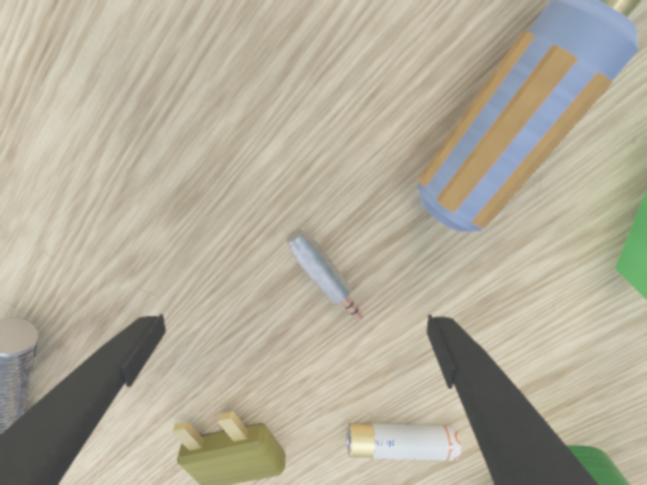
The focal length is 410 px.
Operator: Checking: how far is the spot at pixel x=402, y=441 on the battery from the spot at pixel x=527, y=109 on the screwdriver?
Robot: It's about 15 cm.
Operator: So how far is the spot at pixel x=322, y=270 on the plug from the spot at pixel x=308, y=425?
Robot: About 10 cm, straight-line.
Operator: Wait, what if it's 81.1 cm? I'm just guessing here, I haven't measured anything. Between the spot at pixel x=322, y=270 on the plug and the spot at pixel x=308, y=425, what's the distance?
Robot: 10 cm
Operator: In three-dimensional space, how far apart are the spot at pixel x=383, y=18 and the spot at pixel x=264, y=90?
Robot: Close to 3.3 cm.
